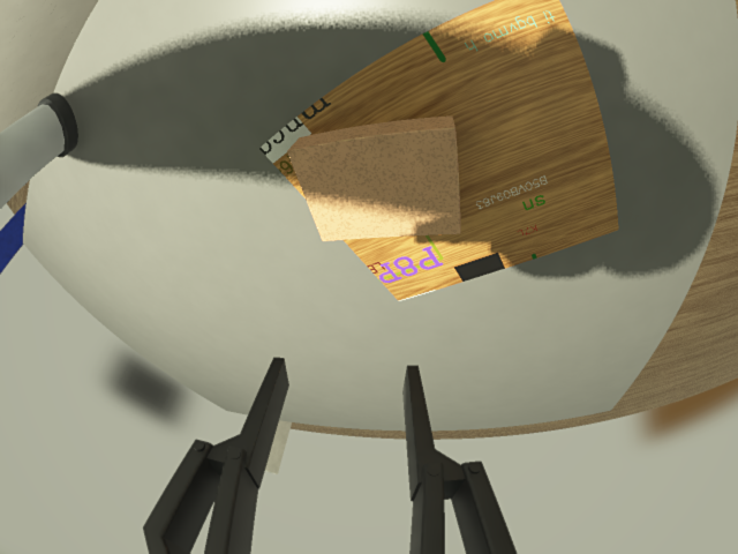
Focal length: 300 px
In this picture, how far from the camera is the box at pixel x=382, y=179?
208 mm
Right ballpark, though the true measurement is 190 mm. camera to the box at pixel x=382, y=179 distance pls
190 mm
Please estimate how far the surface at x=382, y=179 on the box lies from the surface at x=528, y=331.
265 mm
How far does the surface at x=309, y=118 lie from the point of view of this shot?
189 mm
